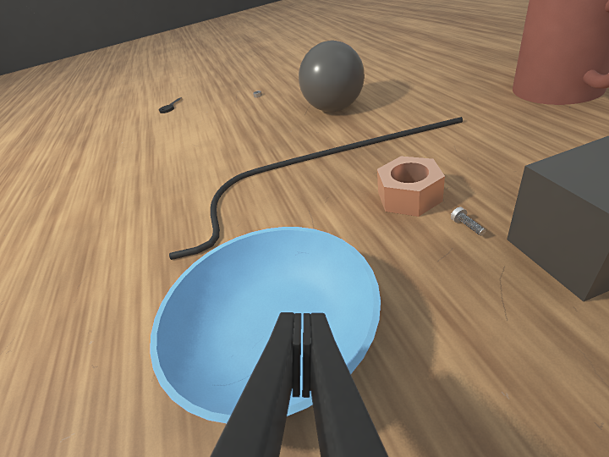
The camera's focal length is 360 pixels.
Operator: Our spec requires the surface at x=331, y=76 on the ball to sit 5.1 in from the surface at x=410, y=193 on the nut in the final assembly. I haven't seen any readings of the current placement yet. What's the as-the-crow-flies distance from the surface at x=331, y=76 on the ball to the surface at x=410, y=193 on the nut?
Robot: Roughly 6.6 in.
